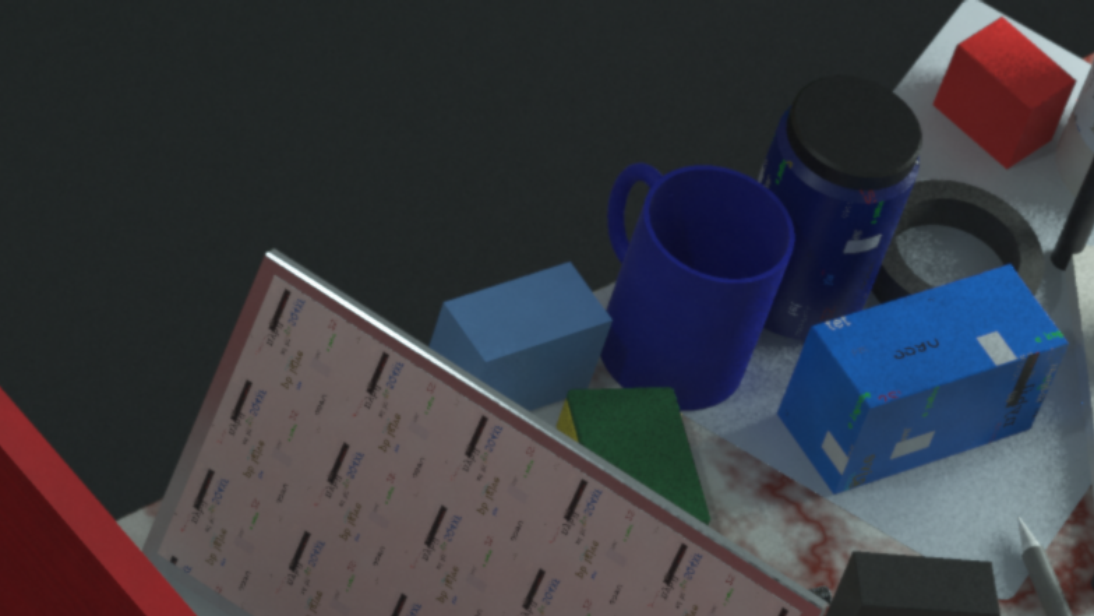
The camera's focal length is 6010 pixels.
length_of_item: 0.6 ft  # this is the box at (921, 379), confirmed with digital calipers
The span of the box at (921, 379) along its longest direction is 0.6 ft.
